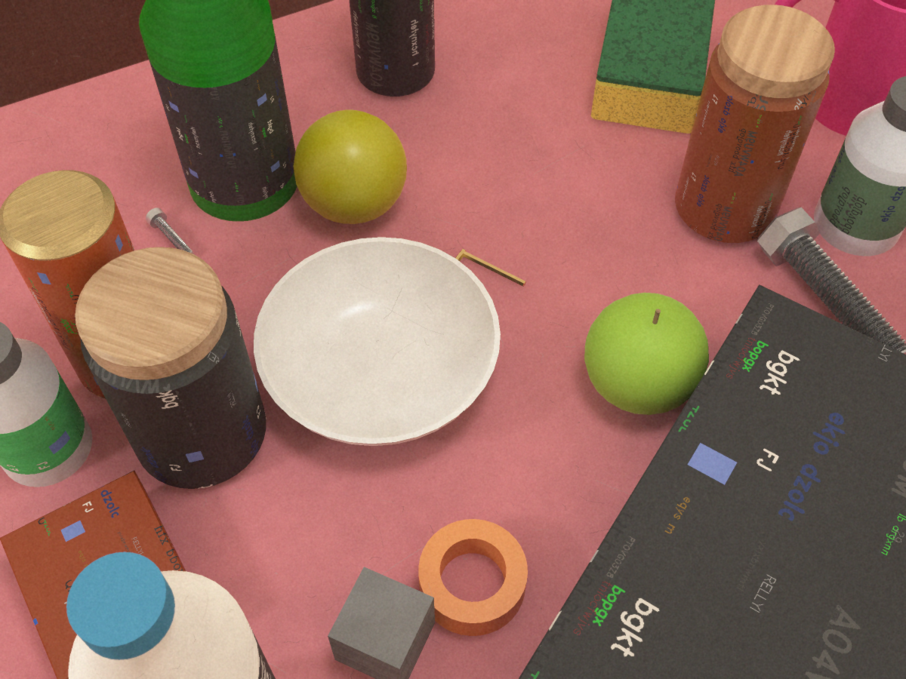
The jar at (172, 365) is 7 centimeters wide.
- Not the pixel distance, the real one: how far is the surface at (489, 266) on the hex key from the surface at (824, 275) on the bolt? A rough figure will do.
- I get 19 centimeters.
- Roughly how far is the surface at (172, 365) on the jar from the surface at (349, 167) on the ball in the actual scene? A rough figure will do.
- Straight line: 19 centimeters.
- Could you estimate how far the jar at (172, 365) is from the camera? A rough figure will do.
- The depth is 48 centimeters.
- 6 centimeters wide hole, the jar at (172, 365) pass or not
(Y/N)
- N
